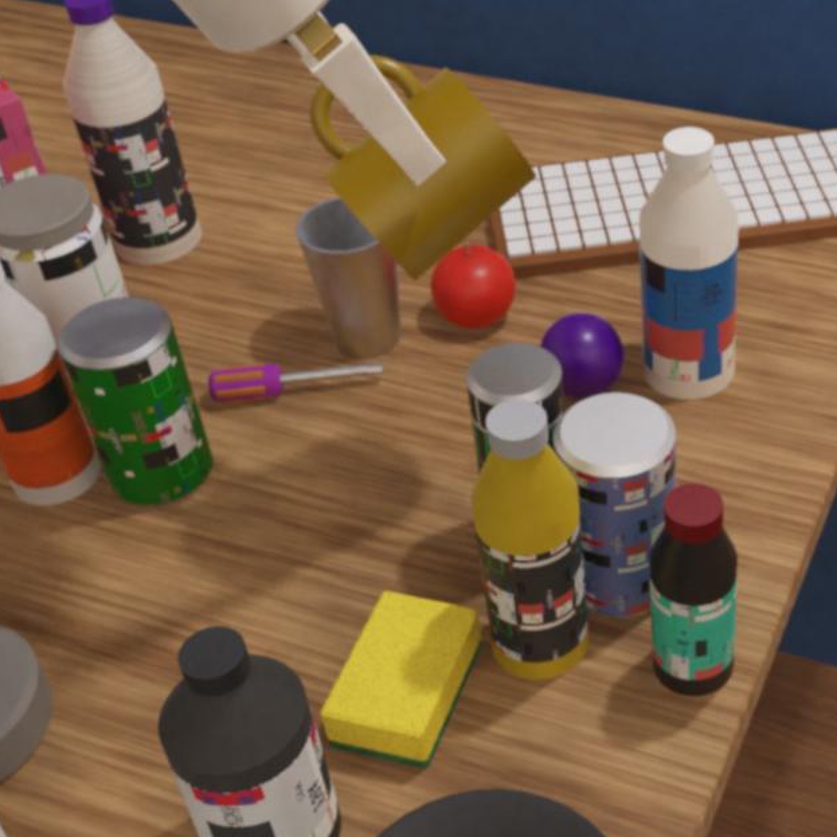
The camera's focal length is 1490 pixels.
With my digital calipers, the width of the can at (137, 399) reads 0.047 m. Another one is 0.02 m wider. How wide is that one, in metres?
That would be 0.067 m.

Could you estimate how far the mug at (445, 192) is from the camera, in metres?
0.571 m from the camera.

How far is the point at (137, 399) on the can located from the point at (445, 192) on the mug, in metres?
0.18 m

